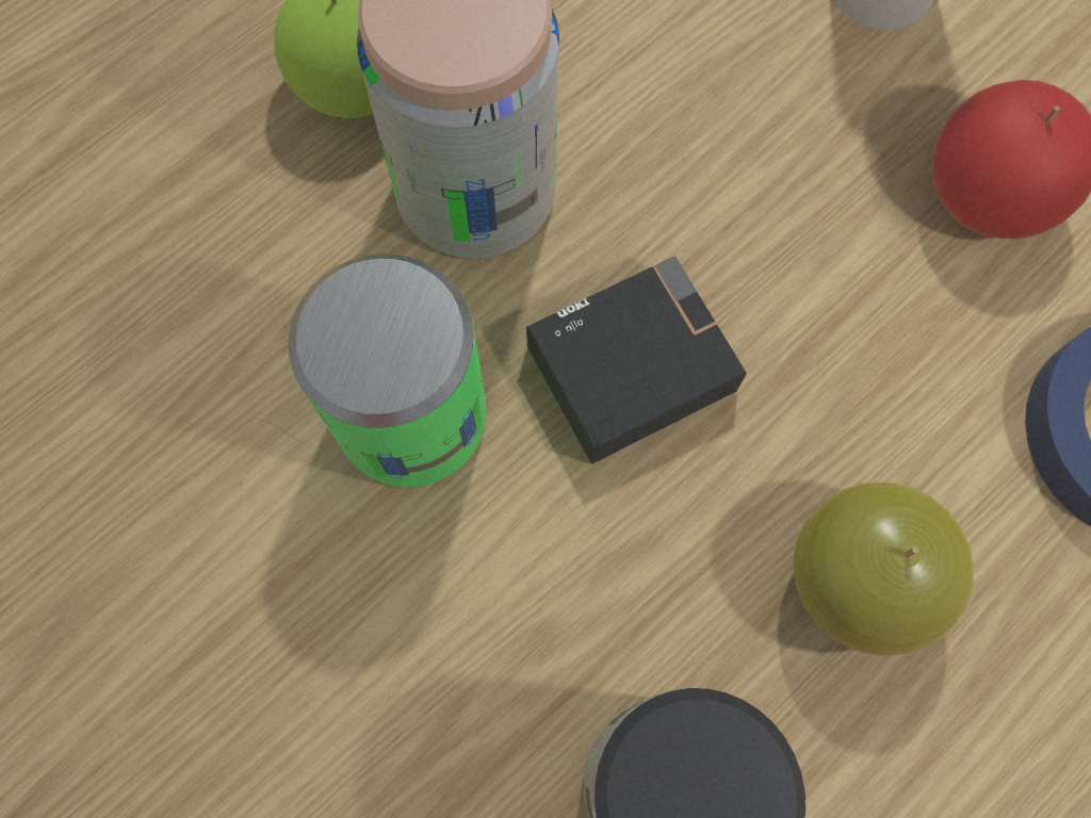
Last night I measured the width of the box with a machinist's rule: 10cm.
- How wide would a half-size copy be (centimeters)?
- 5 centimetres
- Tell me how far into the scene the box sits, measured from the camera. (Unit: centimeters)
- 59.7 centimetres
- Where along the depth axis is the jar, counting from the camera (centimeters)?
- 50.5 centimetres
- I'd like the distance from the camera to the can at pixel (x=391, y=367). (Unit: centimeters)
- 49.2 centimetres
